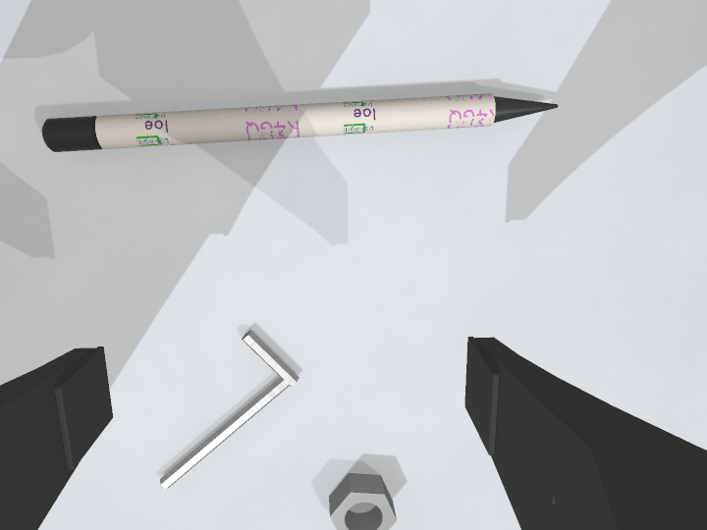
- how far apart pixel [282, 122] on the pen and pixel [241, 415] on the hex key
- Approximately 9.1 cm
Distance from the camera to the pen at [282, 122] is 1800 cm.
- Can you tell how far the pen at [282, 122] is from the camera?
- Roughly 14.1 cm. The 1800 cm figure must have the wrong number or unit.
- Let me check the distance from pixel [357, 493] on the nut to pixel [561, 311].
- Approximately 8.8 cm
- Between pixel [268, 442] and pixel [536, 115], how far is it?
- Approximately 13.2 cm
